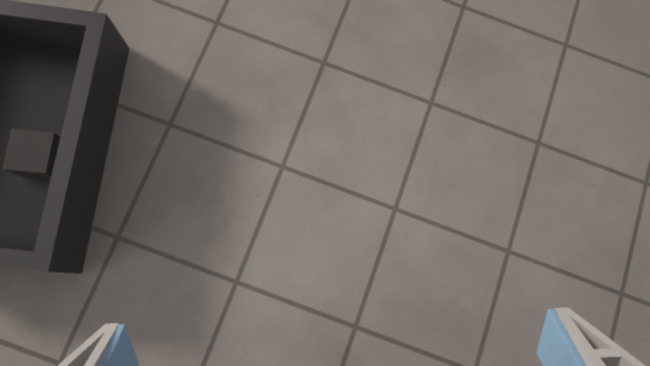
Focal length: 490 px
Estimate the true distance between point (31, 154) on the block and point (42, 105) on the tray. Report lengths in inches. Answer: about 1.4 in
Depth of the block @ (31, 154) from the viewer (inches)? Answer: about 8.2 in
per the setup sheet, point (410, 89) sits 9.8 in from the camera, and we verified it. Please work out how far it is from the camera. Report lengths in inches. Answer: 9.8 in
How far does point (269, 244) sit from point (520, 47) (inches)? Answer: about 6.5 in
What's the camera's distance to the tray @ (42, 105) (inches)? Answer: about 9.1 in
